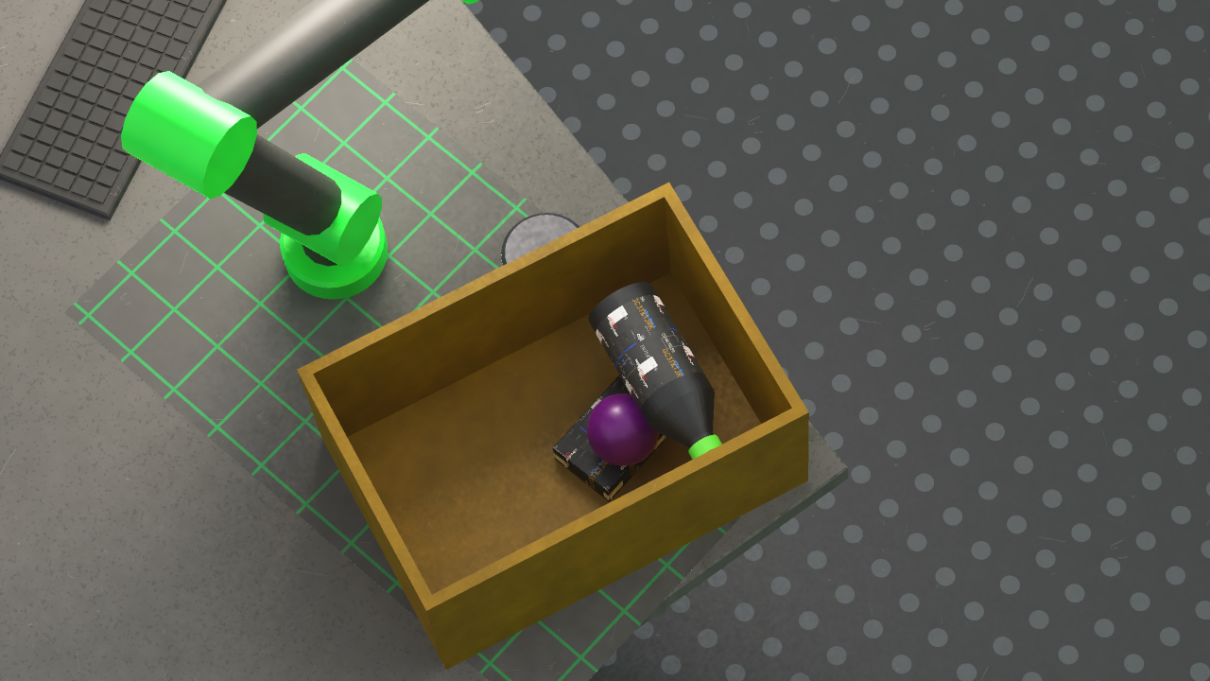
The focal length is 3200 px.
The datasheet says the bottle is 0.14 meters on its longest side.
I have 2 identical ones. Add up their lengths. 0.28 meters
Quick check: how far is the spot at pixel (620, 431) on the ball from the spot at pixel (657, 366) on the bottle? 0.06 meters
